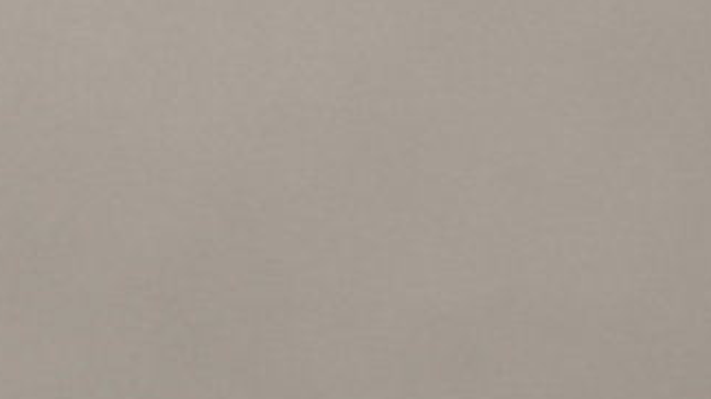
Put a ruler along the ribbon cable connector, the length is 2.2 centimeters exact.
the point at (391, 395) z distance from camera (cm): 16.1
